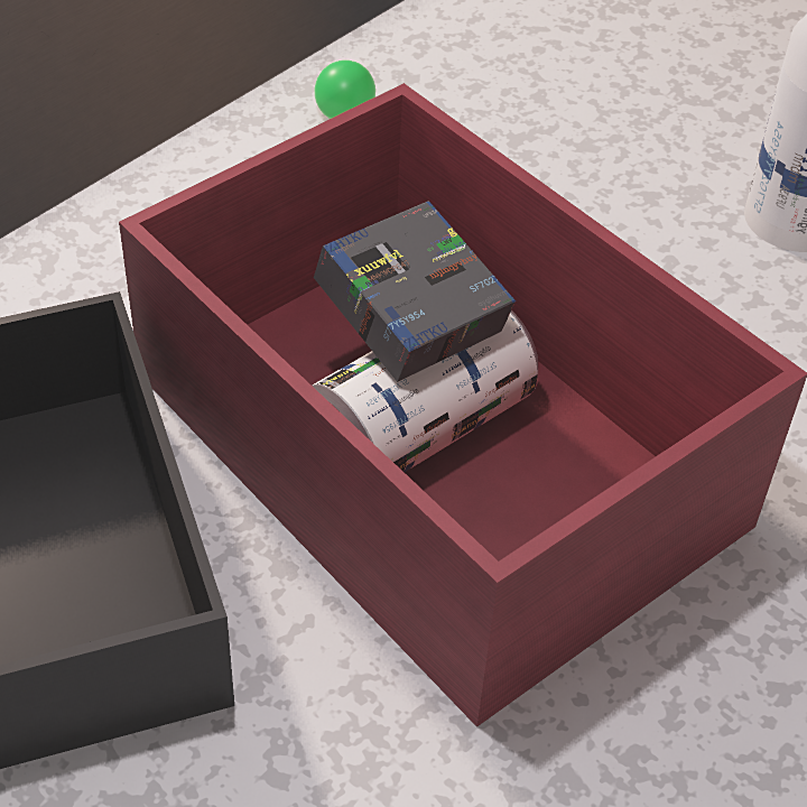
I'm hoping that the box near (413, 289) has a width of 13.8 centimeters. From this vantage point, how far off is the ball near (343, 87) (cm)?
102.6 centimeters
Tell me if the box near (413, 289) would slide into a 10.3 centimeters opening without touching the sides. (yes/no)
Yes
